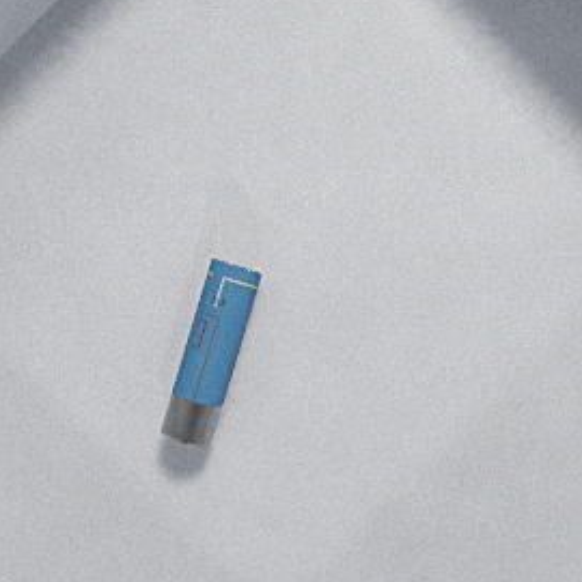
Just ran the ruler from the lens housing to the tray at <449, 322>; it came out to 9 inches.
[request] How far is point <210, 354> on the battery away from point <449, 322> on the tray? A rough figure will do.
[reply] 3 inches
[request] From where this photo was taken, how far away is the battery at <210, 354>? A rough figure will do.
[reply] 9 inches
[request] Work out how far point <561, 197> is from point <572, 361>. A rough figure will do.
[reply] 2 inches
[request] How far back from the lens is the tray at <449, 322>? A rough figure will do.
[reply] 9 inches
